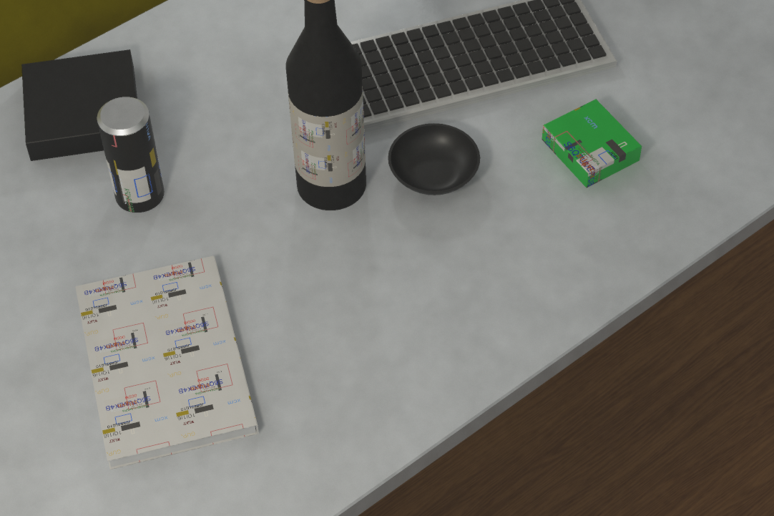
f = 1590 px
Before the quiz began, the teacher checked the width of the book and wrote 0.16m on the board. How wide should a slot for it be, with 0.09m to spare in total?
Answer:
That would be 0.25m.
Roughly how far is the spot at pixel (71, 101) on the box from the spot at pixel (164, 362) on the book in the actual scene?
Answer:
It comes to 0.4m.
